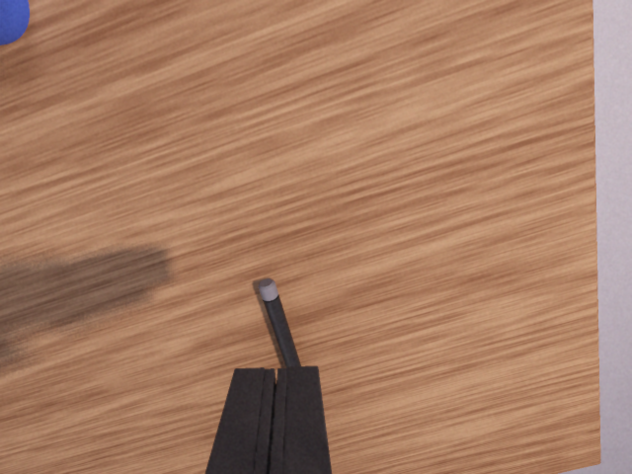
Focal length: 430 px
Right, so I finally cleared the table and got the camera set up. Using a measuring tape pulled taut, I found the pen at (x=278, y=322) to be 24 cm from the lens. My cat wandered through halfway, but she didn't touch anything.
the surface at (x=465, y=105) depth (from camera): 19.5 cm
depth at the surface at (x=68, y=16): 17.1 cm
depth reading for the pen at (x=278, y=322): 24 cm
